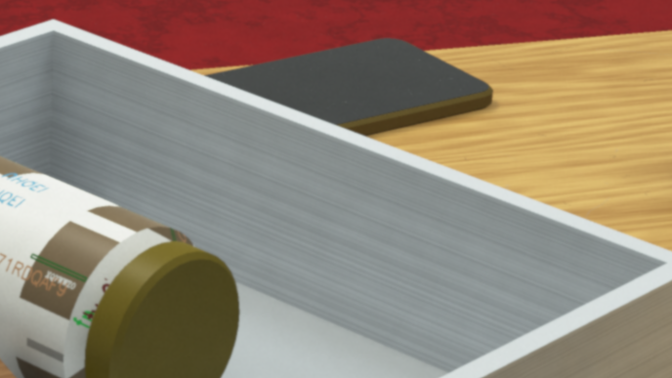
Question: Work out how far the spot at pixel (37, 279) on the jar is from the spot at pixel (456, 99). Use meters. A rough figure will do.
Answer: 0.35 m

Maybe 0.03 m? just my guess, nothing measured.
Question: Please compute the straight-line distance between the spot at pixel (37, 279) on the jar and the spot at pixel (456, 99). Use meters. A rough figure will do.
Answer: 0.35 m

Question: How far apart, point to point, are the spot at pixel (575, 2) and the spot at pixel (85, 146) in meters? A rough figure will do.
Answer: 3.17 m

